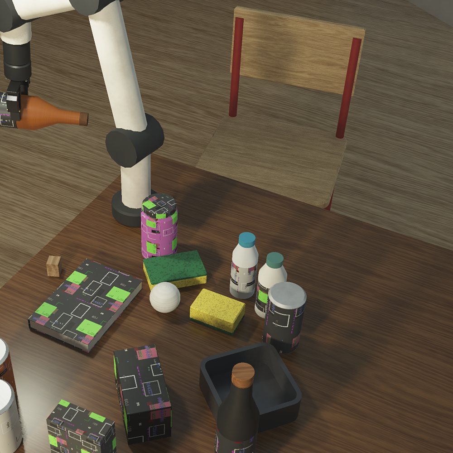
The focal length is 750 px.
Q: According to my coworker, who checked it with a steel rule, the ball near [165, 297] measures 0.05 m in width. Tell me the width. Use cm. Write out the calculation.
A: Physical span ≈ 5.0 cm, as given
There's nothing to calculate: the width is 5.0 cm.
